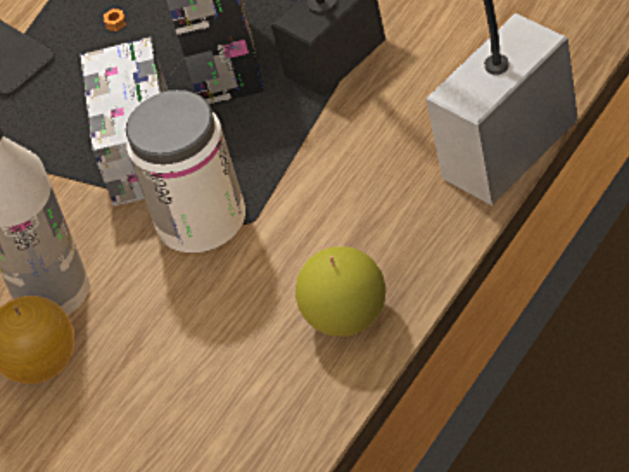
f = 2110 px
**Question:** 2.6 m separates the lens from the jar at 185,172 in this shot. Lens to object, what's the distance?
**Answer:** 2.6 m

